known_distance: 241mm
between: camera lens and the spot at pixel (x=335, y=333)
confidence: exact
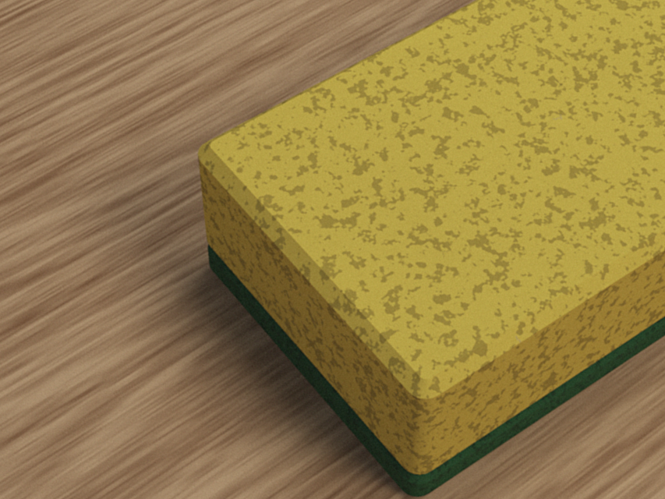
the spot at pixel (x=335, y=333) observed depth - 241mm
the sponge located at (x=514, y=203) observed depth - 246mm
